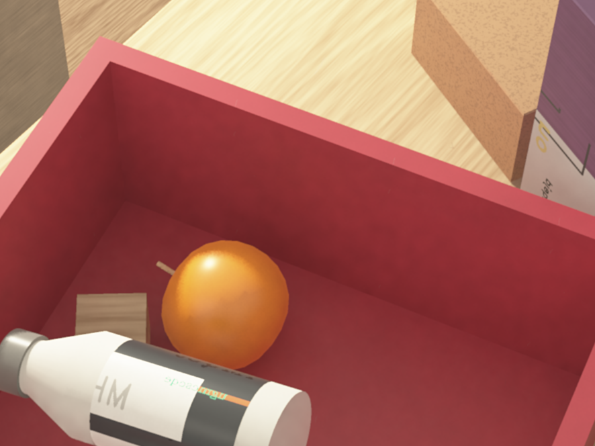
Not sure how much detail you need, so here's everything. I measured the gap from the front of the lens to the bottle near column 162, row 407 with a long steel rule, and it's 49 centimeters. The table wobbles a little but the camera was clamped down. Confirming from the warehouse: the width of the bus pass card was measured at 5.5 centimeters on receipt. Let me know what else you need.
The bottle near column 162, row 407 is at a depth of 49 centimeters.
